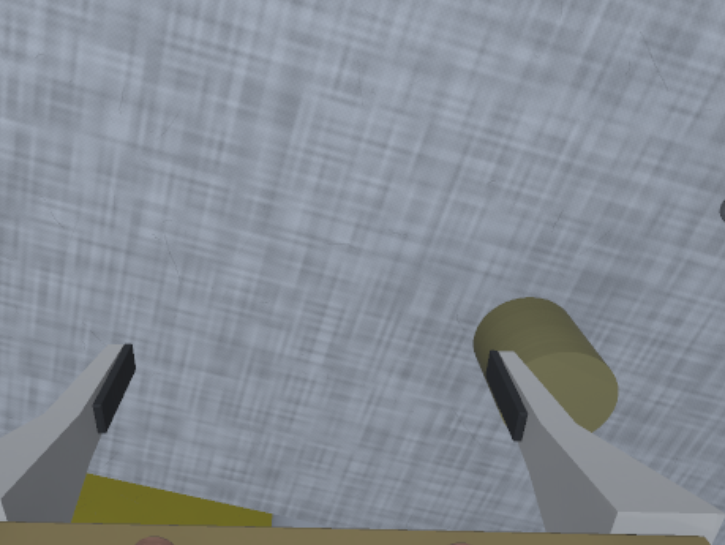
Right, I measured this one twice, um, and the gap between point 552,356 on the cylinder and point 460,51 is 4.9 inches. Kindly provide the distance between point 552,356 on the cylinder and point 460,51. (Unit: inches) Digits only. 4.9
